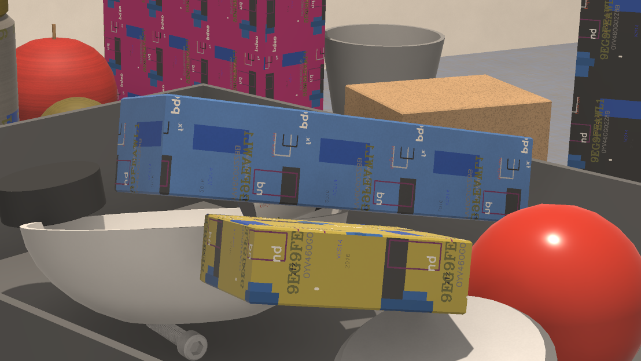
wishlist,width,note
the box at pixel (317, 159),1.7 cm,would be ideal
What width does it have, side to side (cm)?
3.9 centimetres.
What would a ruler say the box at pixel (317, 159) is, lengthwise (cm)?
18.9 centimetres.
